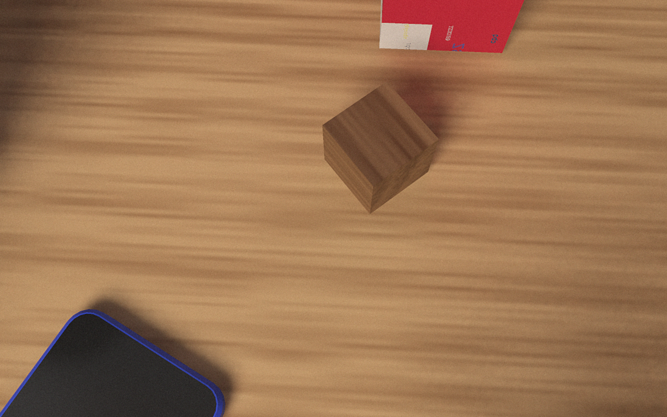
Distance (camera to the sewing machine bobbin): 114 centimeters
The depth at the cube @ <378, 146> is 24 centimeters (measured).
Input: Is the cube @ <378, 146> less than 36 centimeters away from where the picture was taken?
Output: Yes
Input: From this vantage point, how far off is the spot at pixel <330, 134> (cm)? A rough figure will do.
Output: 24 centimeters
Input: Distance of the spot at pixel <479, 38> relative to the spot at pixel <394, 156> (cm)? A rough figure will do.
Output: 8 centimeters
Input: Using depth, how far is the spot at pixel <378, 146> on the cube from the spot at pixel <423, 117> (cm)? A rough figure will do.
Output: 5 centimeters
